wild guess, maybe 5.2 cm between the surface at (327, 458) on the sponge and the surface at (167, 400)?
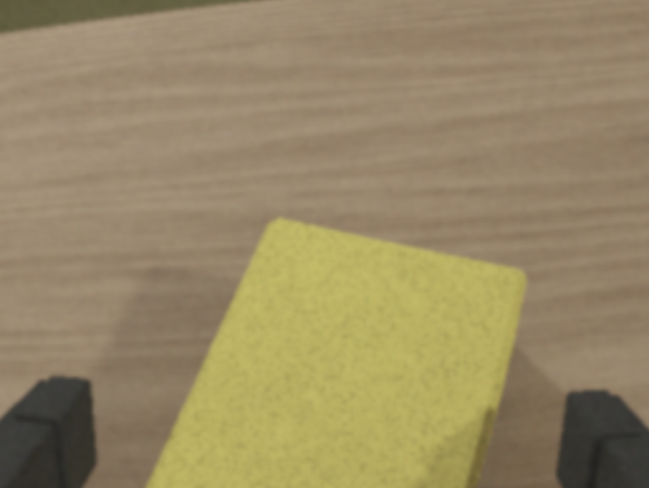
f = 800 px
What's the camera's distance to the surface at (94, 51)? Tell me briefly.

The surface at (94, 51) sits 30 cm from the camera.

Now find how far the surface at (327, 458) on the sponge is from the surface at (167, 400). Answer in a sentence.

The surface at (327, 458) on the sponge and the surface at (167, 400) are 6.6 cm apart.

